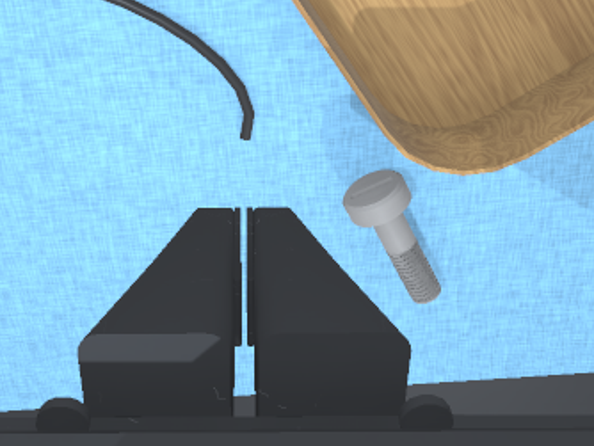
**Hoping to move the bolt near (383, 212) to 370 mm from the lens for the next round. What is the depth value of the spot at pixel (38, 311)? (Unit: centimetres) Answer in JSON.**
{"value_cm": 47.3}

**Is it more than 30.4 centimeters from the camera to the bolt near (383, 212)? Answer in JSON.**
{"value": true}

